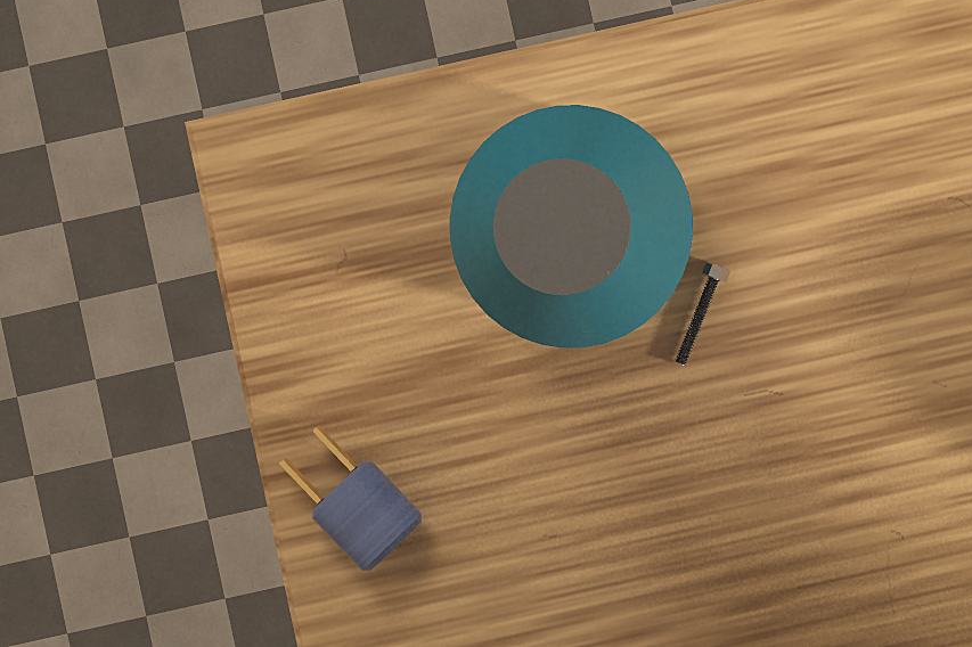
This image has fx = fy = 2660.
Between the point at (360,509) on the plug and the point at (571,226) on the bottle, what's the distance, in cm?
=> 17.2 centimeters
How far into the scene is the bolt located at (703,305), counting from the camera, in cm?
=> 73.7 centimeters
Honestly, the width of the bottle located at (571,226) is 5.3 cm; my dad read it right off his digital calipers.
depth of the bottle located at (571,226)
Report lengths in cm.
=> 54.4 centimeters
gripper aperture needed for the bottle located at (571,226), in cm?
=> 5.3 centimeters
